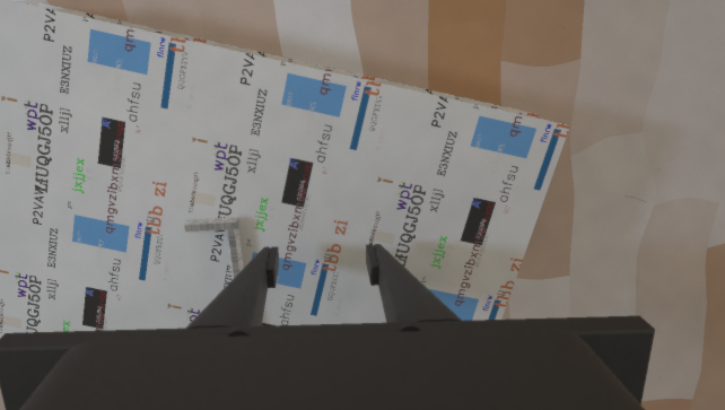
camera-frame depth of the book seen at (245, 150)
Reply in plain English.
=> Relative to the camera, the book seen at (245, 150) sits at a depth of 6.2 in.
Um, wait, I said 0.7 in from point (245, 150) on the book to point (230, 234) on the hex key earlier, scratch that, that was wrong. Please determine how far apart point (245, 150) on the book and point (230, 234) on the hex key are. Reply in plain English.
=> The segment joining point (245, 150) on the book and point (230, 234) on the hex key has a length of 1.1 in.
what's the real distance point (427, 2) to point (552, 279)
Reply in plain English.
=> As the crow flies, point (427, 2) to point (552, 279) is 4.7 in.
